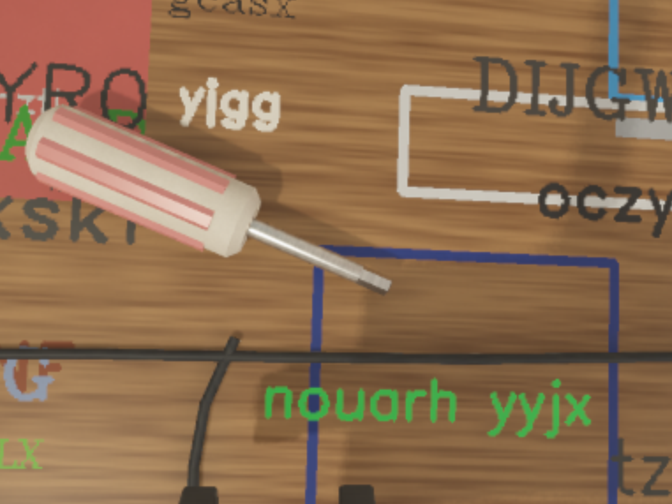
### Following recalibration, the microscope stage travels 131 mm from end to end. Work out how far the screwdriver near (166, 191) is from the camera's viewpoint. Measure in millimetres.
176 mm

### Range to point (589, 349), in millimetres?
211 mm

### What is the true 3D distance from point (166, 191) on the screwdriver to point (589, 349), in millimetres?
146 mm

